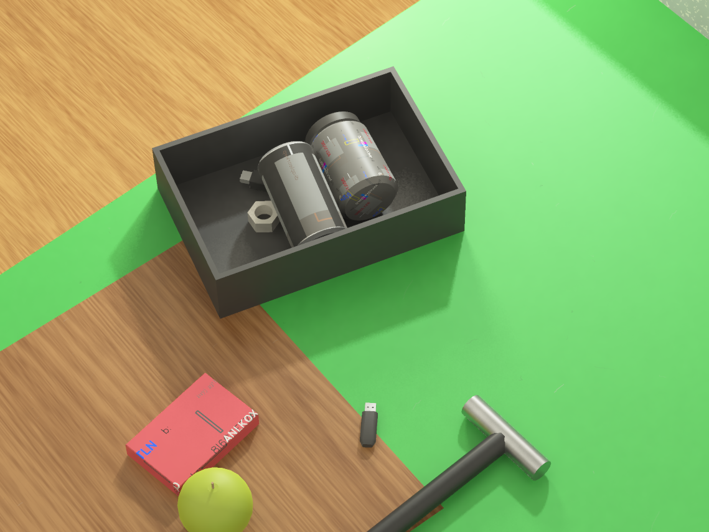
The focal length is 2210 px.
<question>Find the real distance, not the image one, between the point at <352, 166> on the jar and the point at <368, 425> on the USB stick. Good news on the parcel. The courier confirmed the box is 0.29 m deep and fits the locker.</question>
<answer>approx. 0.31 m</answer>
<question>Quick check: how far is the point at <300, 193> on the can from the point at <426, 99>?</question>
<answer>approx. 0.26 m</answer>
